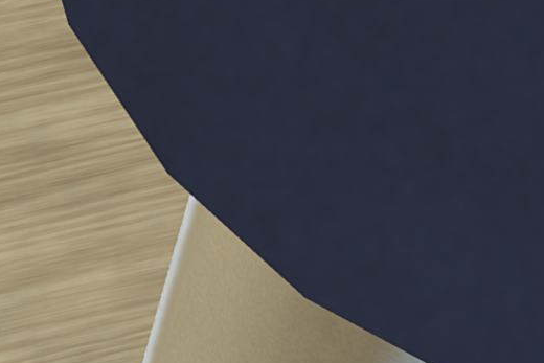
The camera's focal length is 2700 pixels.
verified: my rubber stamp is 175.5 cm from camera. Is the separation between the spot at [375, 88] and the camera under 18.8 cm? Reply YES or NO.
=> NO
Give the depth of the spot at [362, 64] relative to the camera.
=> Roughly 28.1 cm from the viewpoint.
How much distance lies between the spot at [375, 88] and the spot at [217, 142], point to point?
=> The distance is about 2.9 cm.
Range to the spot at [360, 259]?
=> Maybe 30.5 cm.
